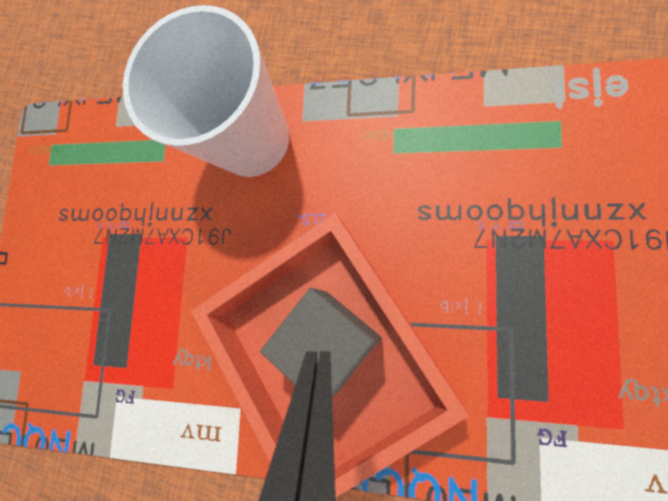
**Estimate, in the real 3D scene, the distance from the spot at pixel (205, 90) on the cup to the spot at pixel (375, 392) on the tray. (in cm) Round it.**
21

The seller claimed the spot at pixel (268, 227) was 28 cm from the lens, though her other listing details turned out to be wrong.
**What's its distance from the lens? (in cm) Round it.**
27

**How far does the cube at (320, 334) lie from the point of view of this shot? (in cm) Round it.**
21

